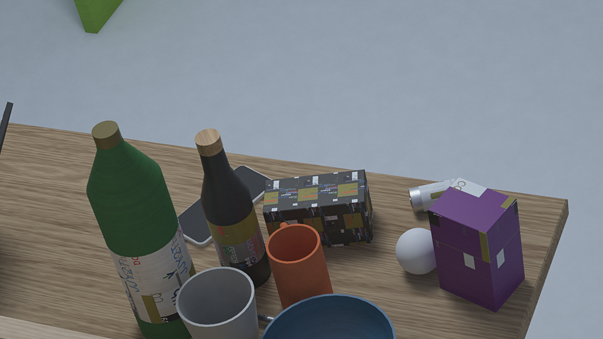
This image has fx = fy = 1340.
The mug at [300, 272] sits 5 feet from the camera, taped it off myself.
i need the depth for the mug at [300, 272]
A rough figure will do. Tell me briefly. The distance from the camera to the mug at [300, 272] is 5 feet.
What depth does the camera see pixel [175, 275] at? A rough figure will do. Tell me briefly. Along the camera's viewing axis, pixel [175, 275] is 5 feet out.
